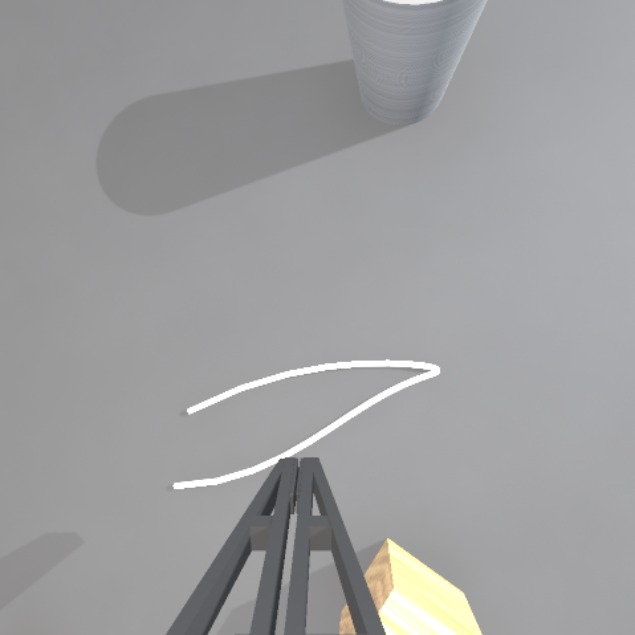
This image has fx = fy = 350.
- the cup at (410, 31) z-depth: 14.6 cm.
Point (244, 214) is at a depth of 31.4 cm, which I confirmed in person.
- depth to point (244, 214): 31.4 cm.
